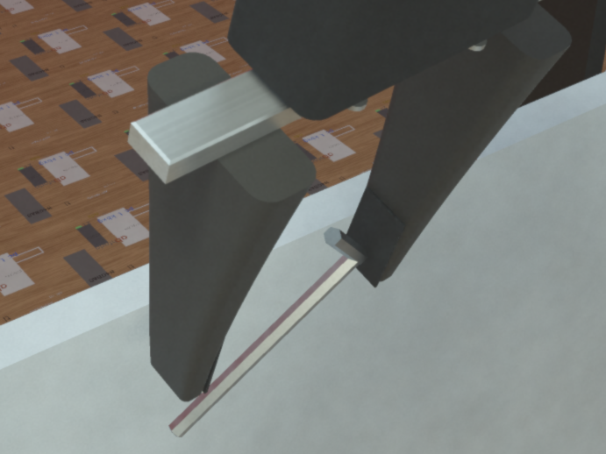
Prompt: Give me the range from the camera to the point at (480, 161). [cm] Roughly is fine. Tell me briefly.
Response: I'd say 51 cm.

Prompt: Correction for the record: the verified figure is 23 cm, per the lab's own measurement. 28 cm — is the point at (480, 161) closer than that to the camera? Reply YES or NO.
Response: YES

